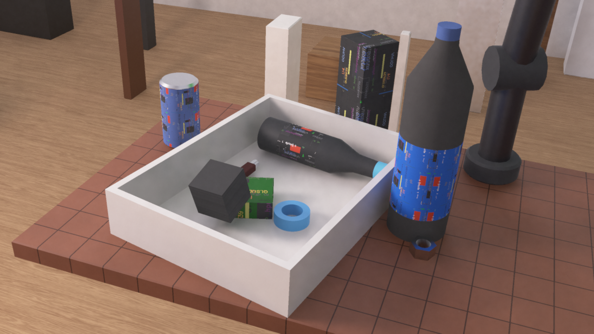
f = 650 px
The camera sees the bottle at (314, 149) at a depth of 106 cm.
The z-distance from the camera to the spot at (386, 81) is 110 cm.
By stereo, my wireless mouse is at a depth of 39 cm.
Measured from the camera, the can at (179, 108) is 109 cm away.
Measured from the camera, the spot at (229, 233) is 93 cm away.
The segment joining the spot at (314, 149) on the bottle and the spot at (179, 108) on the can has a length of 24 cm.
